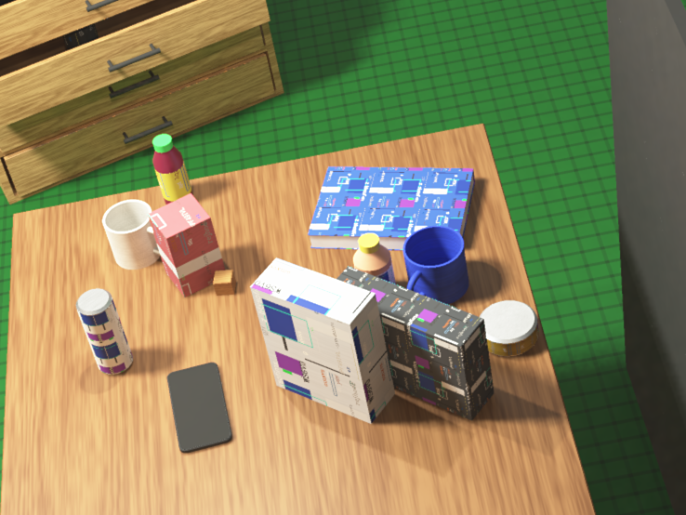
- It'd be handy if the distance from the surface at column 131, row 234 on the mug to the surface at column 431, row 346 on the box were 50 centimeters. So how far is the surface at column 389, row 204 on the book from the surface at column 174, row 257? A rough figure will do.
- The distance is about 35 centimeters.
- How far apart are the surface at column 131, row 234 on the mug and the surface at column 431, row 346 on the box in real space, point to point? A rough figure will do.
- The distance is about 58 centimeters.
